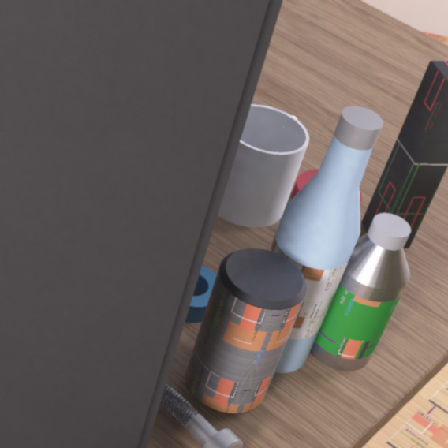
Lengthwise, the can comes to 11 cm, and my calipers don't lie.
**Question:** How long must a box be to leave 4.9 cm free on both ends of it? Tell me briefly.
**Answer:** That would be 20.8 cm.

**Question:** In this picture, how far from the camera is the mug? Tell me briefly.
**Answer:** 80.4 cm.

